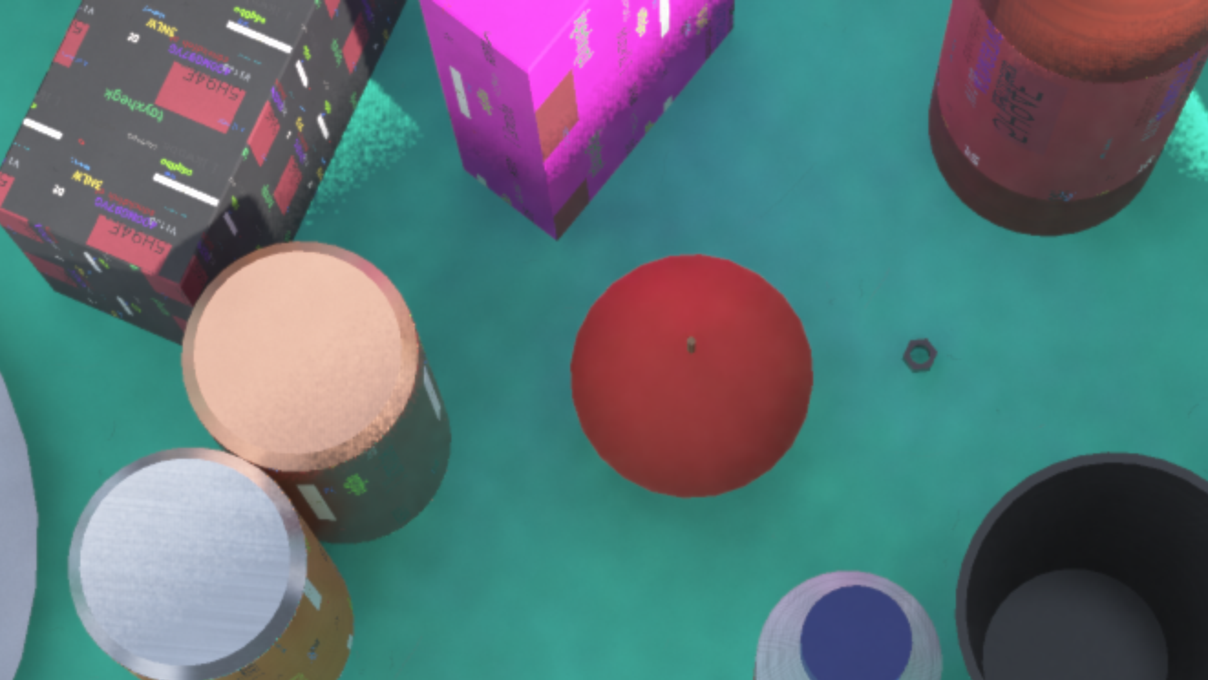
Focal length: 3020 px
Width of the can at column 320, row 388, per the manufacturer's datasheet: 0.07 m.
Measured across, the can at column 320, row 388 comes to 0.07 m.
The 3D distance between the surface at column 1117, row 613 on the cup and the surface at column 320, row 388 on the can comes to 0.307 m.
